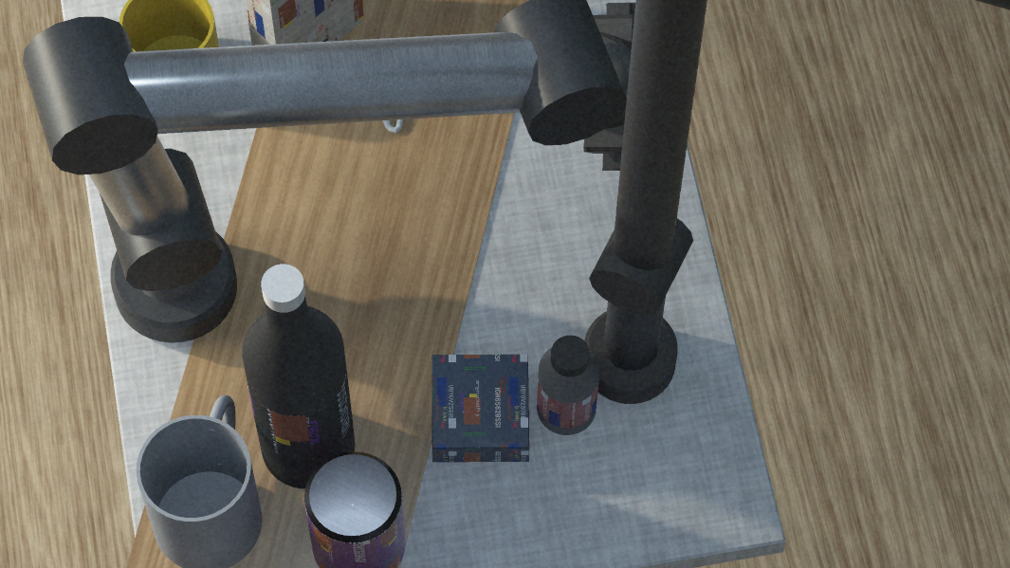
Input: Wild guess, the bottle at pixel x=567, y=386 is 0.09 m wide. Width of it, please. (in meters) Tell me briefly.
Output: The span of the bottle at pixel x=567, y=386 from edge to edge is 0.05 m.
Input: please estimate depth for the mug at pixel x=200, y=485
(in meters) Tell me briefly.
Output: The distance between the lens and the mug at pixel x=200, y=485 is 2.14 m.
